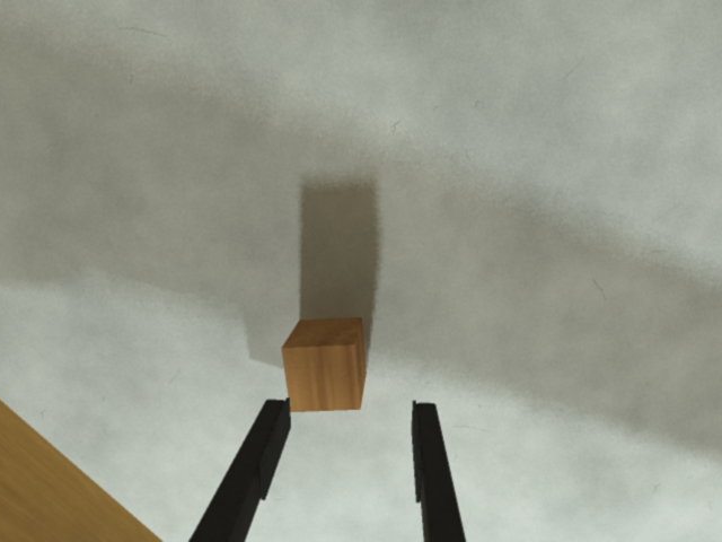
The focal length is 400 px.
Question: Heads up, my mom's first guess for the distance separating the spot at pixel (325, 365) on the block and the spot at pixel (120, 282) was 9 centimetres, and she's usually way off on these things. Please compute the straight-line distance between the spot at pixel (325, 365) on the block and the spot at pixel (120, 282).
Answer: approximately 10.4 centimetres

